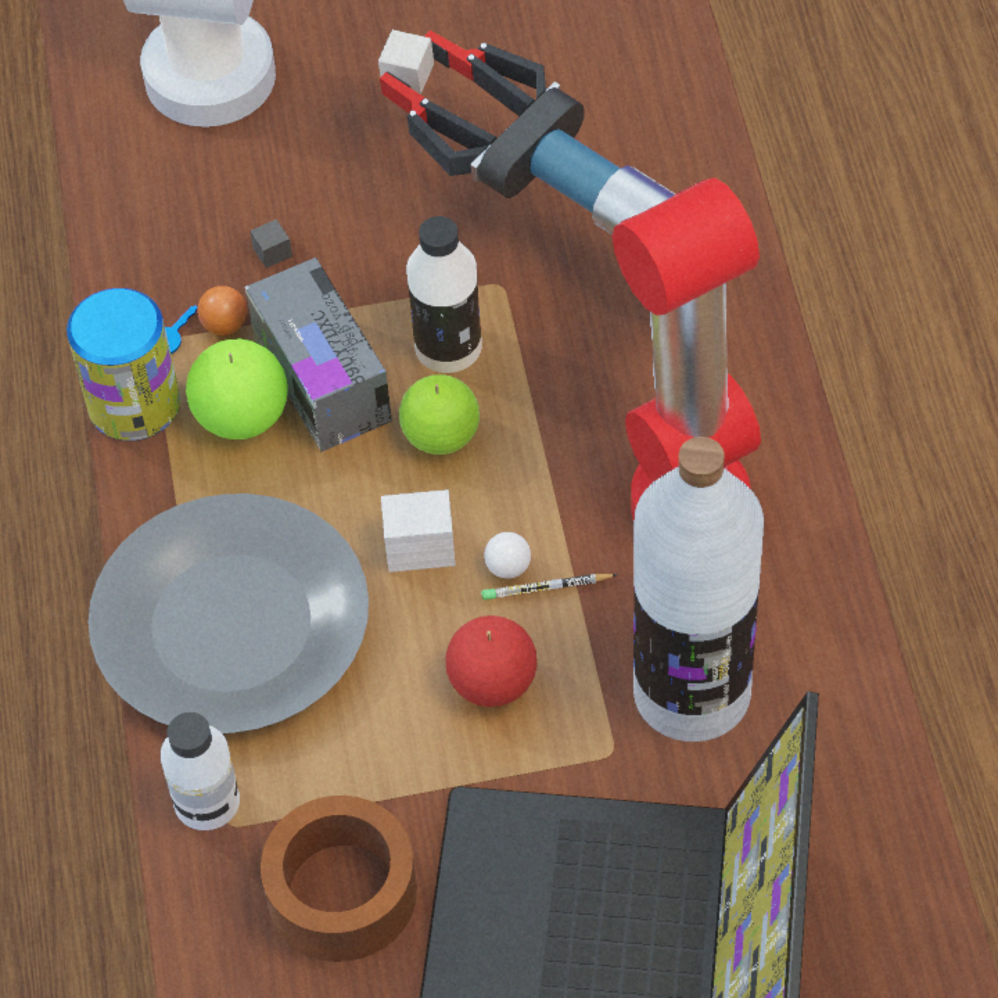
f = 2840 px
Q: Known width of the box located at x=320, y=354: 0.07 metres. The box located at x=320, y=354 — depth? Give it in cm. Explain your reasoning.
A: True size ≈ 7.0 cm (your figure)
Endpoints: (286, 373), (360, 329)
Apparent size = √((360 - 286)² + (373 - 329)²) = 86 px
Depth = focal length × true size / apparent size = 2840 × 7.0 / 86 = 231.2 cm
